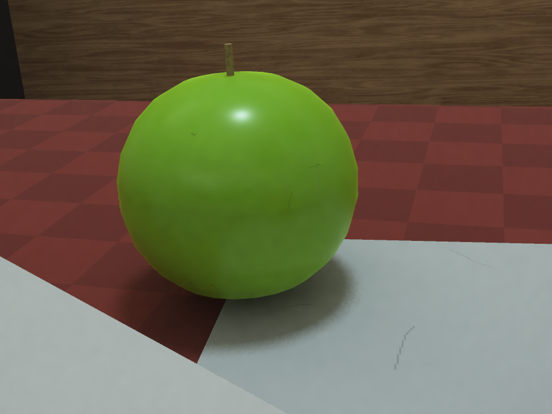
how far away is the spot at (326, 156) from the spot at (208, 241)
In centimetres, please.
4 cm
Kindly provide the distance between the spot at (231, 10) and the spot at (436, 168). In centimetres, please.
Straight line: 252 cm.
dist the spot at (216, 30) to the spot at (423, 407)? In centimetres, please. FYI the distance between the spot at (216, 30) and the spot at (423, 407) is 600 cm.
Straight line: 600 cm.
